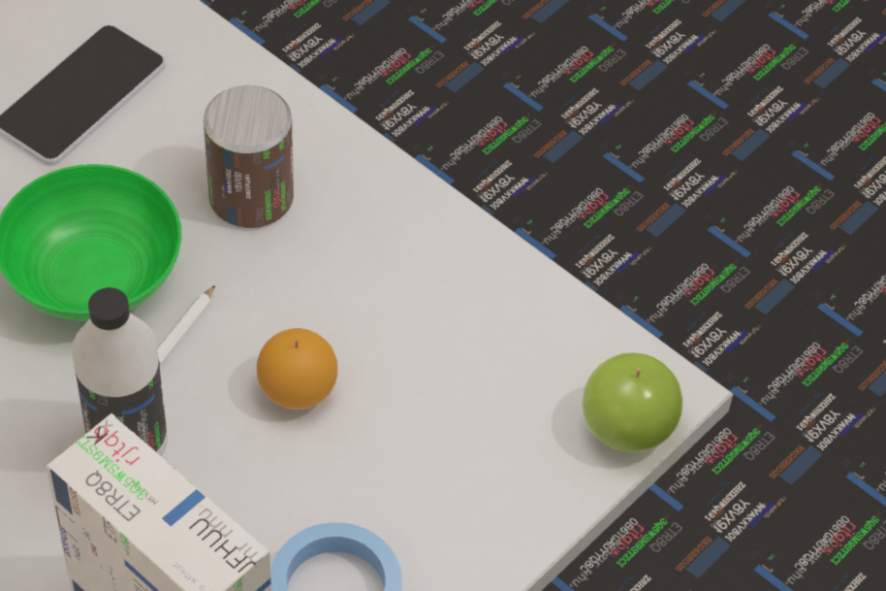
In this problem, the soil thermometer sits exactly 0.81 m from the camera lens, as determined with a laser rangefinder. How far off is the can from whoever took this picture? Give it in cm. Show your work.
Real size ≈ 12.5 cm
Edges: (247, 85), (250, 228)
Size in pixels = √((250 − 247)² + (228 − 85)²) = 143 px
Focal length ≈ 2220 px
Distance from the camera = focal length × real size / size in pixels = 2220 × 12.5 / 143 = 194.1 cm
